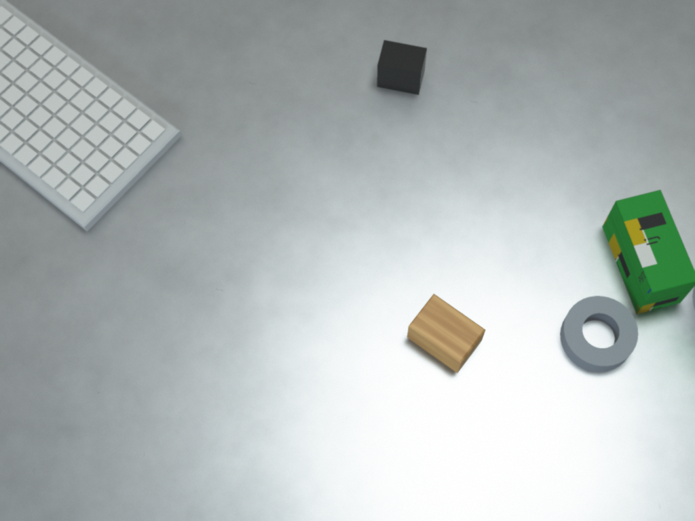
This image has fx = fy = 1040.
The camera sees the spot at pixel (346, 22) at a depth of 1.049 metres.
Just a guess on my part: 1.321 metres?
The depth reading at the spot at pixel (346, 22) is 1.049 metres.
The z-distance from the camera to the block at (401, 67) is 0.981 metres.
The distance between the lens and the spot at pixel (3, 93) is 1.003 metres.
